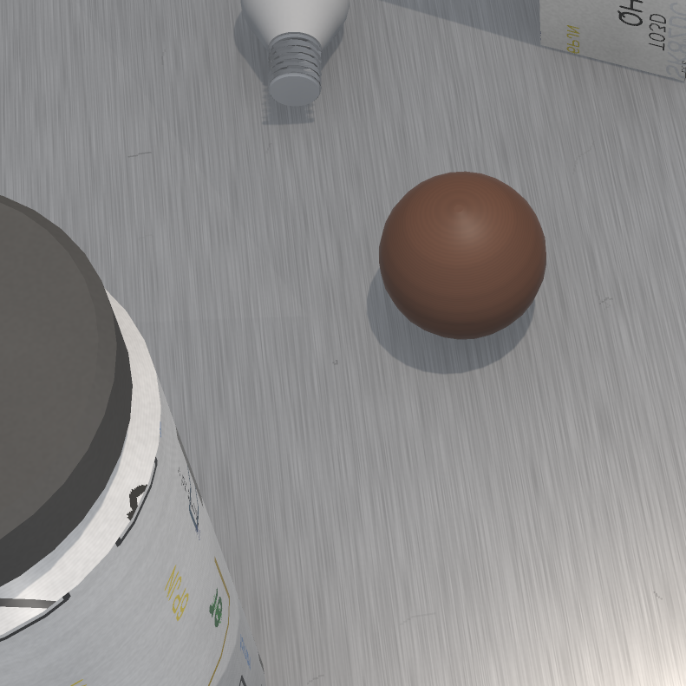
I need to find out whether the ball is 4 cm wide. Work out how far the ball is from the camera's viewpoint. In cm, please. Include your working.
True span ≈ 3.4 cm
Endpoints: (379, 255), (545, 255)
Span in pixels = 545 − 379 = 166 px
Focal length ≈ 1980 px
Depth = focal length × true span / span in pixels = 1980 × 3.4 / 166 = 40.6 cm
